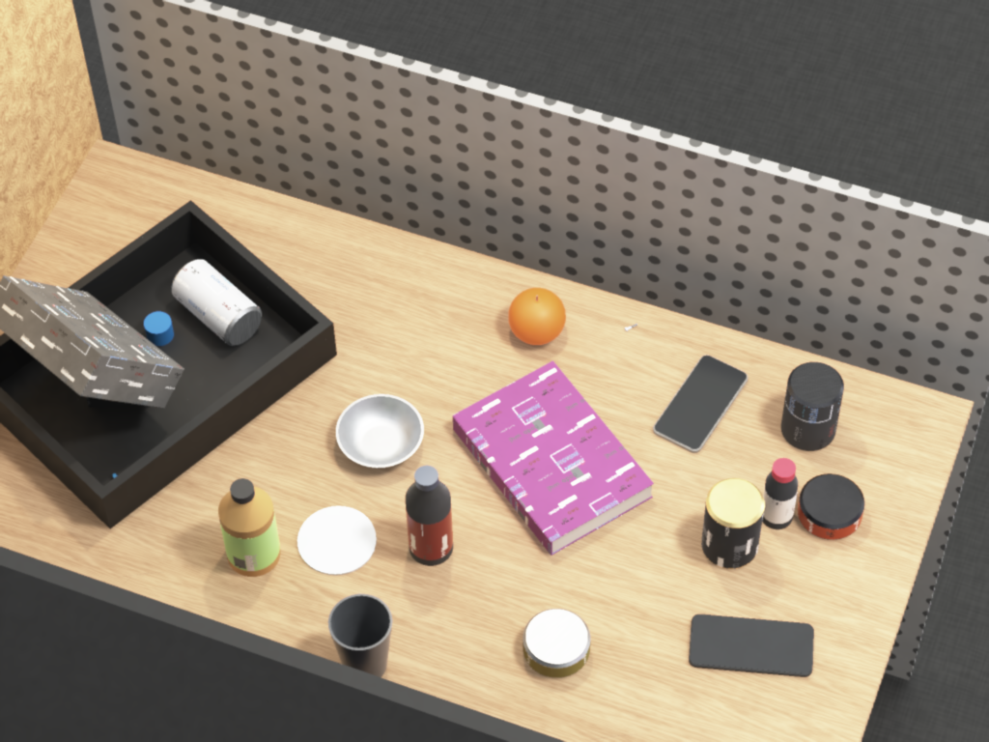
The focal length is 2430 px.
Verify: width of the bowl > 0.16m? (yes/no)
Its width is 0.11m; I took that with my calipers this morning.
No.
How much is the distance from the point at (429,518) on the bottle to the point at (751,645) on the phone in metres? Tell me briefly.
0.41m
